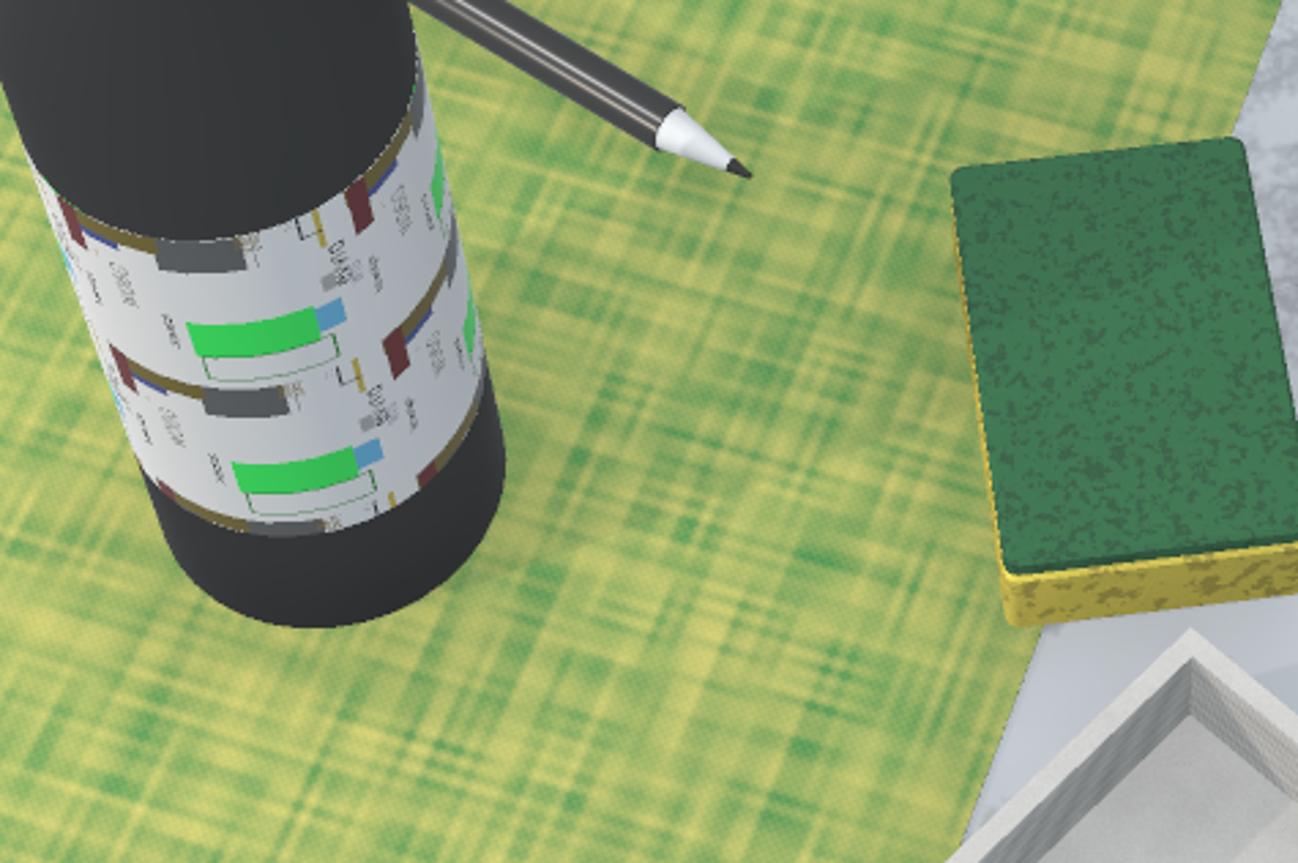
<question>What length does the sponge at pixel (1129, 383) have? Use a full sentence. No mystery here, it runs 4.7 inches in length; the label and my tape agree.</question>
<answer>Along its longest axis, the sponge at pixel (1129, 383) measures 4.7 inches.</answer>
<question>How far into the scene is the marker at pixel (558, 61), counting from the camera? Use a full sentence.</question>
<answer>The marker at pixel (558, 61) is at a depth of 43.8 inches.</answer>
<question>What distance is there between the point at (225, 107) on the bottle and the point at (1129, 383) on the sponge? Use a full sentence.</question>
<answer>Going straight from the point at (225, 107) on the bottle to the point at (1129, 383) on the sponge covers 10.3 inches.</answer>
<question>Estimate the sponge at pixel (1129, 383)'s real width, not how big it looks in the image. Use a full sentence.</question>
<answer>The span of the sponge at pixel (1129, 383) from edge to edge is 3 inches.</answer>
